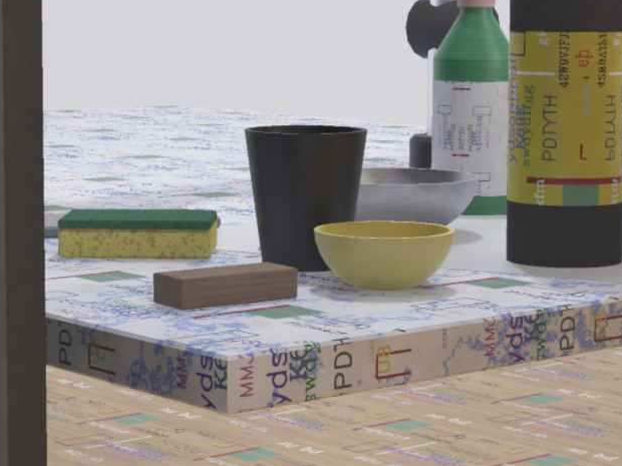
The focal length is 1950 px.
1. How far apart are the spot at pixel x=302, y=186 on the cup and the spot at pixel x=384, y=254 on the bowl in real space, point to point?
105 millimeters
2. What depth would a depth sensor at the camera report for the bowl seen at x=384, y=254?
1125 millimeters
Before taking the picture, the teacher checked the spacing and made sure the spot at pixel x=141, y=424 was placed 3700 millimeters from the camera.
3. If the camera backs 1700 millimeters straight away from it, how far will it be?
5400 millimeters
